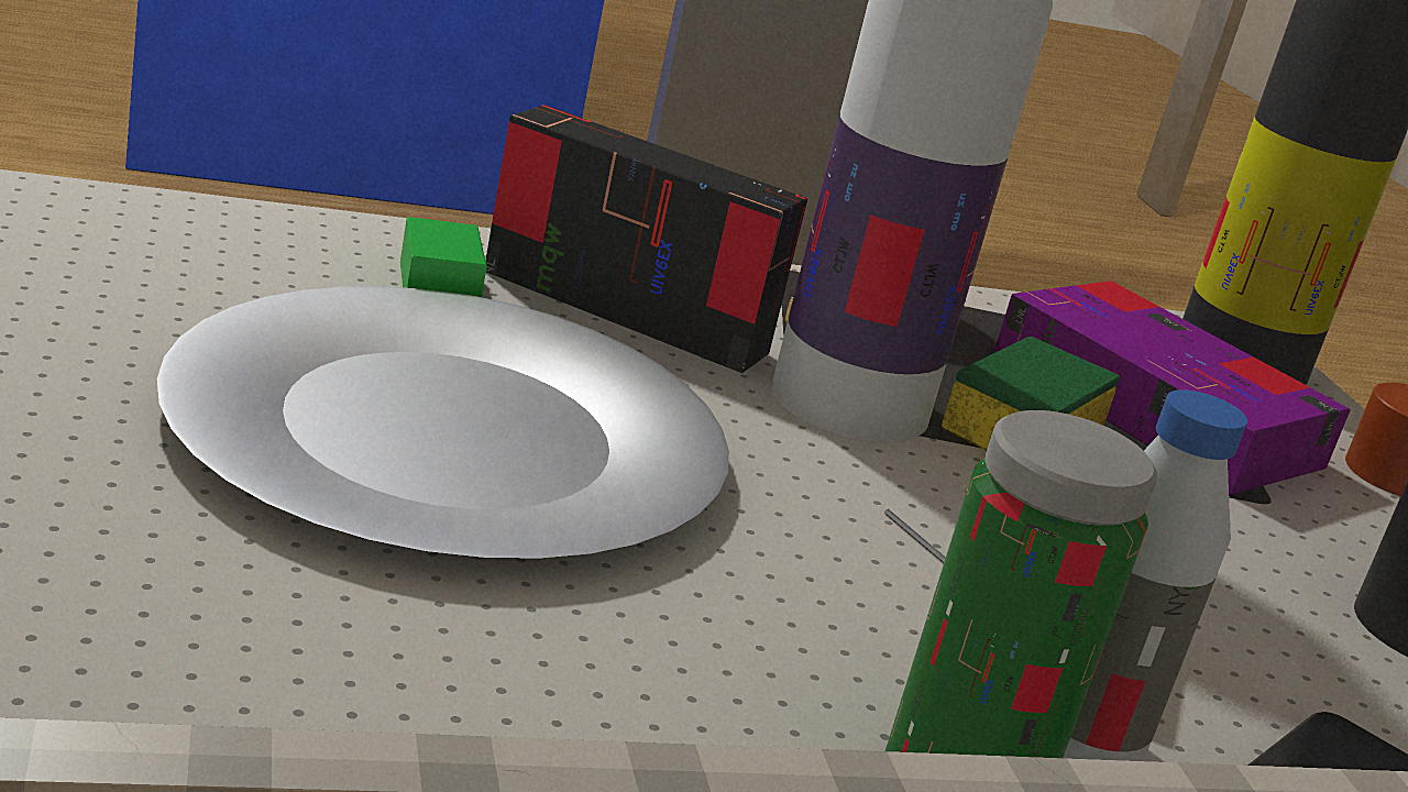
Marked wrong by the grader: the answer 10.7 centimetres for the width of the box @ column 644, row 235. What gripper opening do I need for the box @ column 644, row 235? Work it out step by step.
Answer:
Distance ~ 97.6 cm
Opposite edges: (608, 321), (669, 150)
Span in the image = sqrt((669 - 608)**2 + (321 - 150)**2) = 182 px
Focal length ~ 1760 px
Physical span = distance * span in the image / focal length = 97.6 * 182 / 1760 = 10.1 cm
